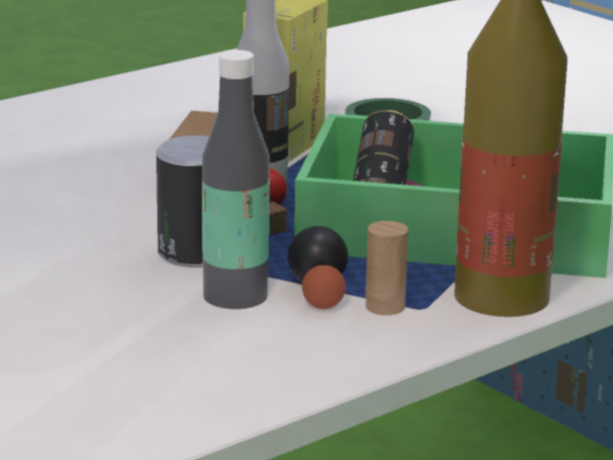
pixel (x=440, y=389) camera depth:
1.53 m
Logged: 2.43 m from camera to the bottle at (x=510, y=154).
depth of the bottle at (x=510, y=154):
2.43 m
